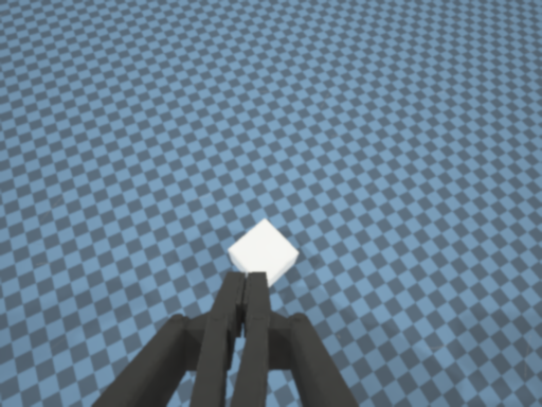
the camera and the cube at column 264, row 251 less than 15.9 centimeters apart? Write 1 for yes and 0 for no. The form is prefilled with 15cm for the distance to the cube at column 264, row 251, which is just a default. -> 0
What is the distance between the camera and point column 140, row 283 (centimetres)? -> 22.1
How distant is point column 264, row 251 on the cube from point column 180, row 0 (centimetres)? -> 32.7
